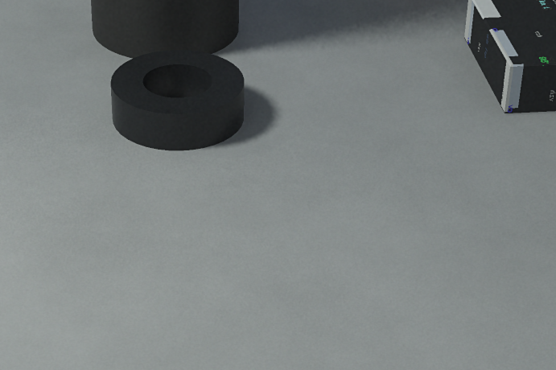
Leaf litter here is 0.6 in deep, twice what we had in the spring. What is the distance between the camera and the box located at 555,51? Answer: 26.3 in
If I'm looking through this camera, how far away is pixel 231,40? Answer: 28.5 in
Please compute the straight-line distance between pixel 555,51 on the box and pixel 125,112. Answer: 8.1 in
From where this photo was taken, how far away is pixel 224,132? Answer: 25.3 in
